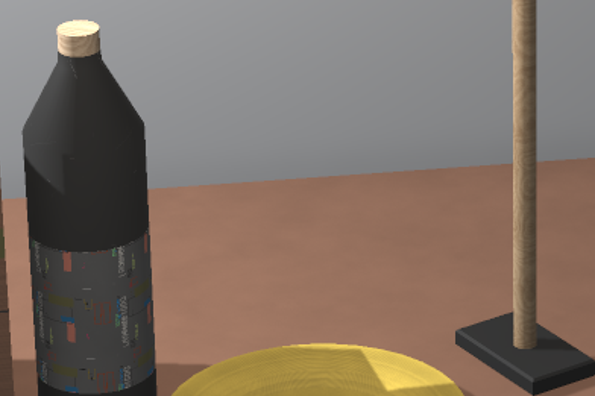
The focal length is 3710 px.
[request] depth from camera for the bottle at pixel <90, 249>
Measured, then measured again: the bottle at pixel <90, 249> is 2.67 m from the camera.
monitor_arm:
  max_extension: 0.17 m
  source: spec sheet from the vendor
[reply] 2.67 m
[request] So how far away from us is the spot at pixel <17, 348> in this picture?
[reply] approximately 2.88 m
